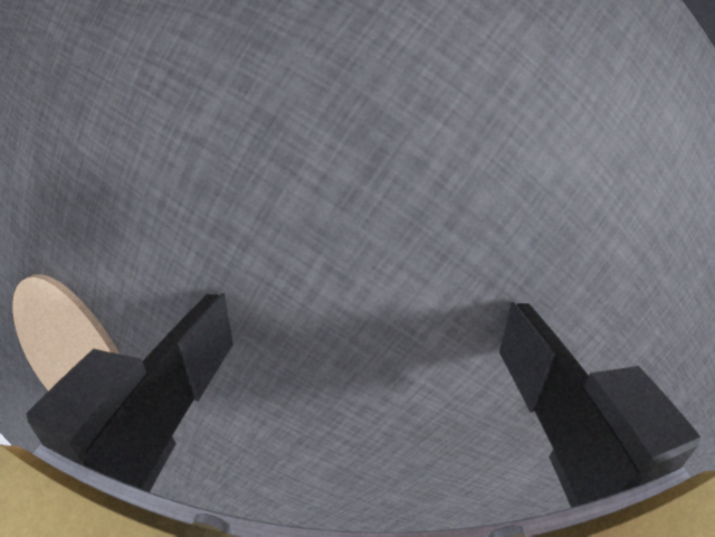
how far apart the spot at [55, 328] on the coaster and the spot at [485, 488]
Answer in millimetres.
222
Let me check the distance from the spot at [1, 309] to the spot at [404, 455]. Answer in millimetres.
239
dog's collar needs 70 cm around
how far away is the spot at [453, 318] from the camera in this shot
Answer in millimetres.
101
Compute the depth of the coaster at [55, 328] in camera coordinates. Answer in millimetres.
112
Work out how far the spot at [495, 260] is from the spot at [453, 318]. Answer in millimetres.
22
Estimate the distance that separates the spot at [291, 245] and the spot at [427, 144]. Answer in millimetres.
47
